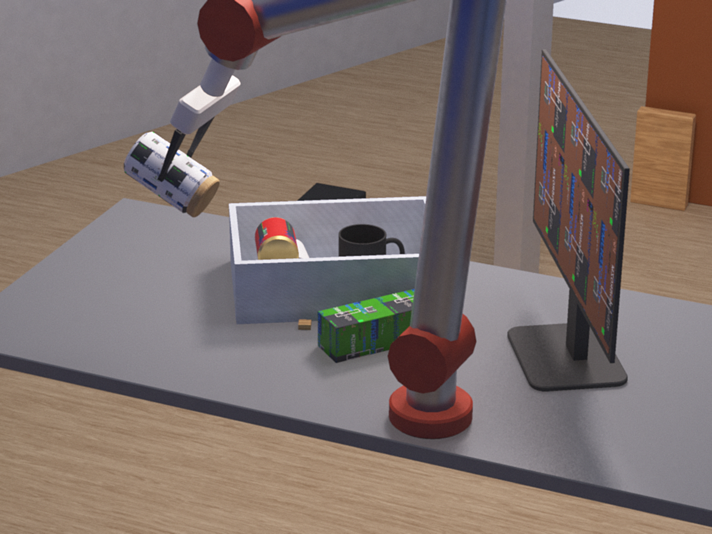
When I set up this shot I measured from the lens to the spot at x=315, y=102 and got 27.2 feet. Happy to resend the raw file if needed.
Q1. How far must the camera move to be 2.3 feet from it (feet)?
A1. 24.9 feet

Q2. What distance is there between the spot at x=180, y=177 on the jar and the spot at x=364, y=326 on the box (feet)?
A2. Roughly 1.7 feet

